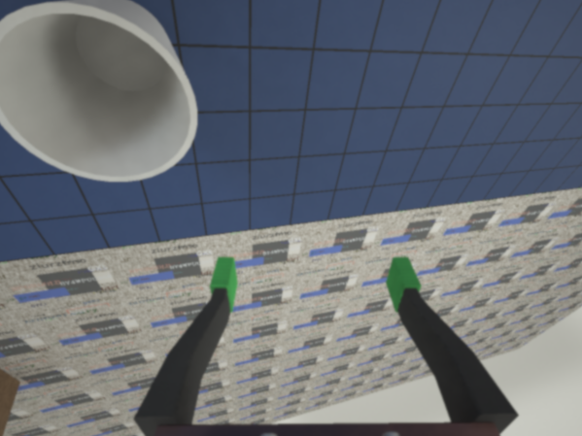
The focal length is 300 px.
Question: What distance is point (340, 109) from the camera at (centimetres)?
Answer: 23.8cm

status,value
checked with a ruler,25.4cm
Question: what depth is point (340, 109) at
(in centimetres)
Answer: 25.4cm

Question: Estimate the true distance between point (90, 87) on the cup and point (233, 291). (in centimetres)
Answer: 14.8cm

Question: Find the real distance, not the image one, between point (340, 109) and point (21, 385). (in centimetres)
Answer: 239cm

